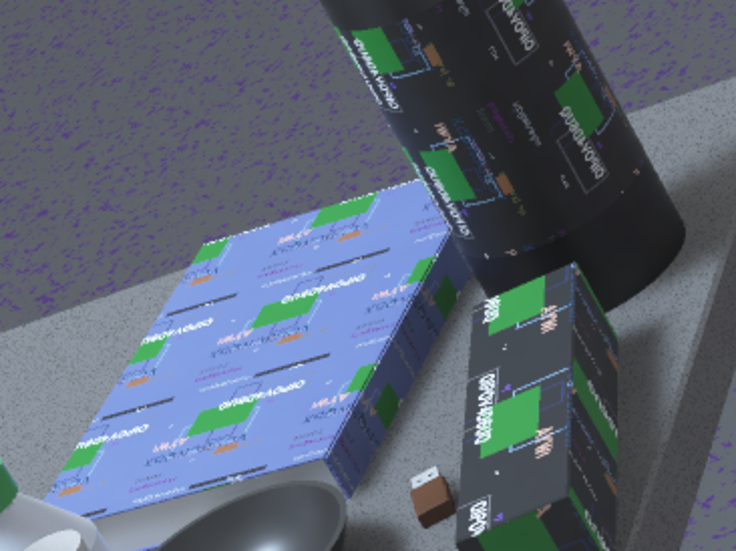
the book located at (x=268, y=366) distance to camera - 188 centimeters
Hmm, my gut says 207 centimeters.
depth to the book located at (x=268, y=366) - 188 centimeters
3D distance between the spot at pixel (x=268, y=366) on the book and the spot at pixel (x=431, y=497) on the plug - 17 centimeters
